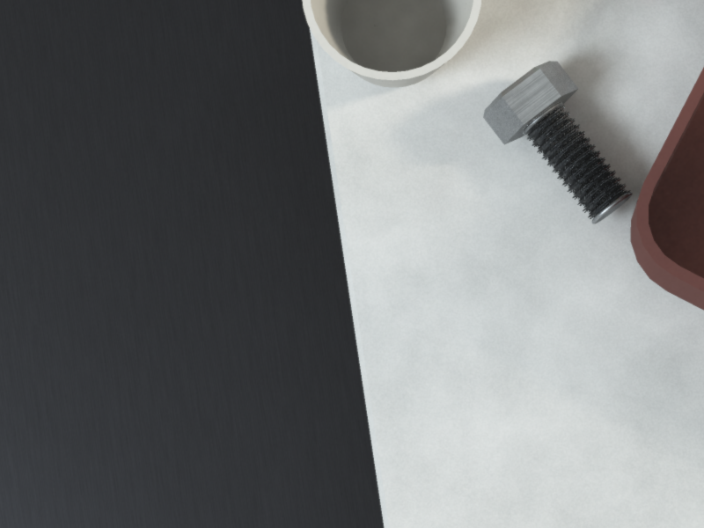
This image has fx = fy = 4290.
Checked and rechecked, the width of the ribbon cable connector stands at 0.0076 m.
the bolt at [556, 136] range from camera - 1.6 m
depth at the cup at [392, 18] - 1.7 m
